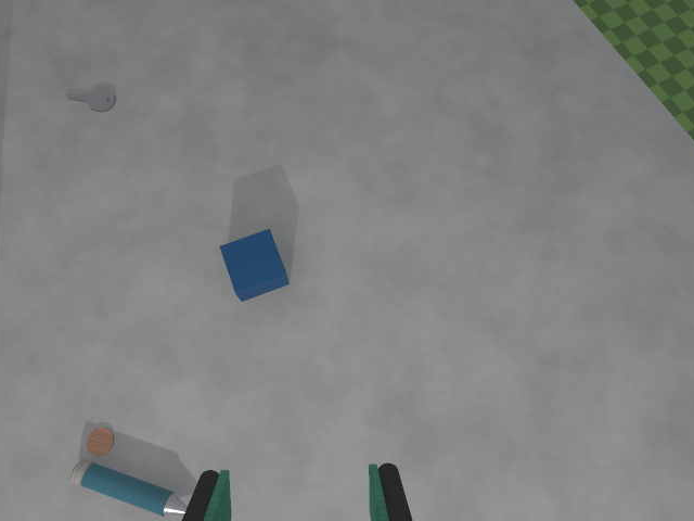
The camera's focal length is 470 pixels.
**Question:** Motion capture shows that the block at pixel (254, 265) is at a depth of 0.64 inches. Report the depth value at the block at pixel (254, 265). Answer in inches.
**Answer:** That 0.64 inches doesn't fit this picture. I'd estimate 14.6 inches.

